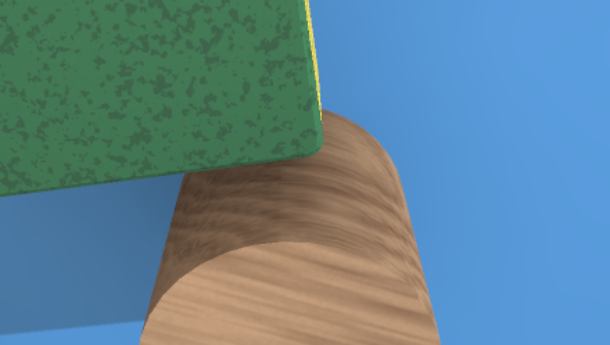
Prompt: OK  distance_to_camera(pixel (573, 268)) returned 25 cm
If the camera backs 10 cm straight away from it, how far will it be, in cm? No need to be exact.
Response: 35 cm

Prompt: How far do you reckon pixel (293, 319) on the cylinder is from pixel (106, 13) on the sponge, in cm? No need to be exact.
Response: 7 cm

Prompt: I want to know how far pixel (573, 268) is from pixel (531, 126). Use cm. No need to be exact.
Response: 5 cm

